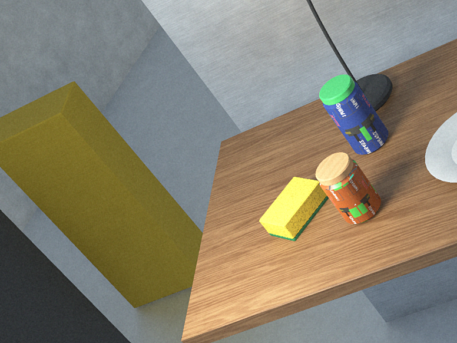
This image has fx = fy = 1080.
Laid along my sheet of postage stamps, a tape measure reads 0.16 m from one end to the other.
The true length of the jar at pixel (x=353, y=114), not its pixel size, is 0.15 m.
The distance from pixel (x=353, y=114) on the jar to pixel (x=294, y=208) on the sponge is 0.19 m.
